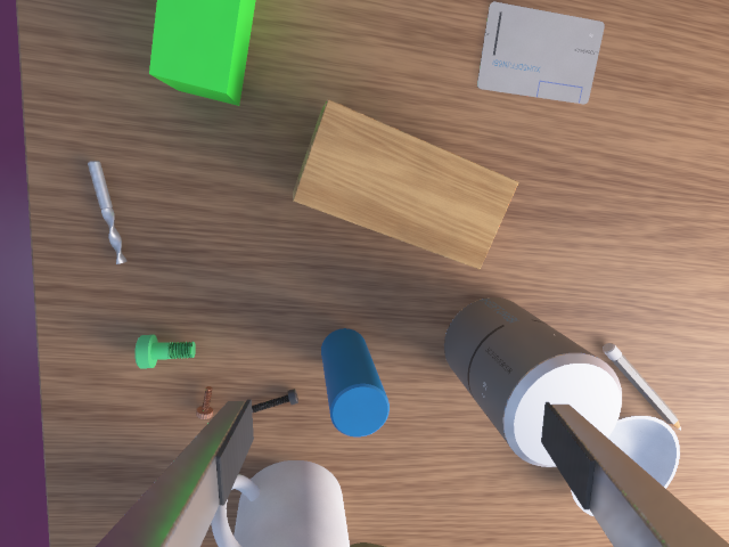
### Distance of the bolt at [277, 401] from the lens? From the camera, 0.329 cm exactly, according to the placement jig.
I think there's been a mix-up: it looks like 0.329 m, not 0.329 cm.

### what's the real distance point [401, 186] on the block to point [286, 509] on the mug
0.234 m

